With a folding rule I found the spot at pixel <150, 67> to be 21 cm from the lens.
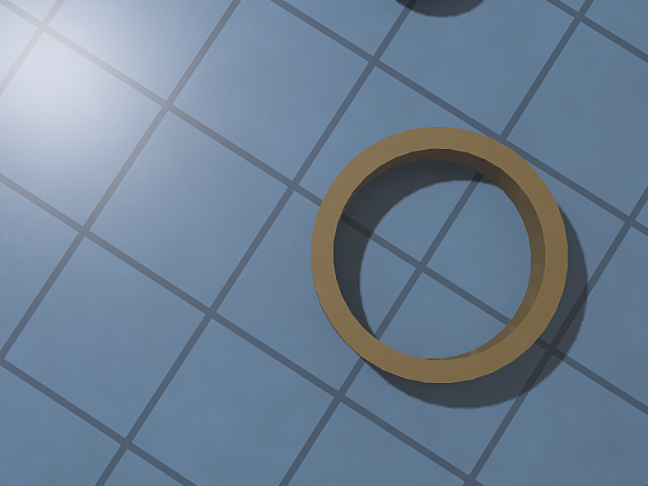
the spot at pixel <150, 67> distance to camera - 21 cm
